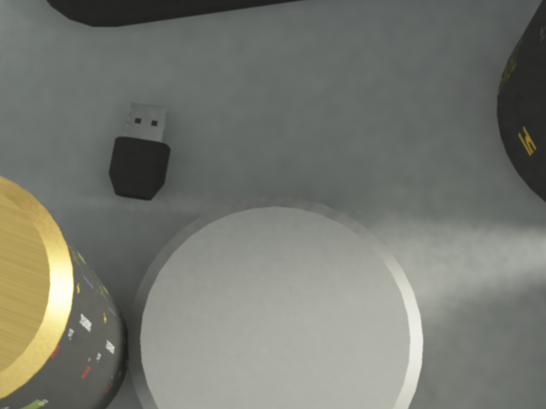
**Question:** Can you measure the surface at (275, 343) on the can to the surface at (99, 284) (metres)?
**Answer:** 0.057

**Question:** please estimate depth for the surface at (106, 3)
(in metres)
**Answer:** 0.417

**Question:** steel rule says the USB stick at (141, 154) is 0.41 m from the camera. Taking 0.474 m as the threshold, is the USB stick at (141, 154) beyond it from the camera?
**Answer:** no

